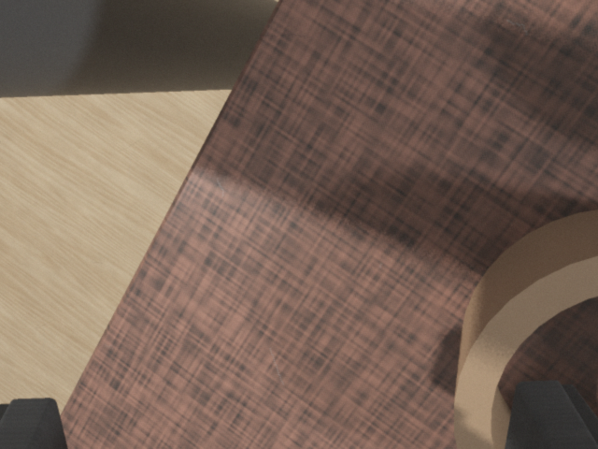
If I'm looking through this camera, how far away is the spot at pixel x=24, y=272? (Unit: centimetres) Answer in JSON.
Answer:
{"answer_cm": 106.8}
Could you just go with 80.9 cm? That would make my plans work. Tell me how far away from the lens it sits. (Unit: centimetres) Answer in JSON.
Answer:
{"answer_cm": 106.8}
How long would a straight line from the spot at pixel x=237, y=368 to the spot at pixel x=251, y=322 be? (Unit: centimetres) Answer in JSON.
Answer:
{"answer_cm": 2}
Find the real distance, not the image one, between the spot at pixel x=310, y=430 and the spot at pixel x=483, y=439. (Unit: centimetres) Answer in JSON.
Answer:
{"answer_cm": 8.5}
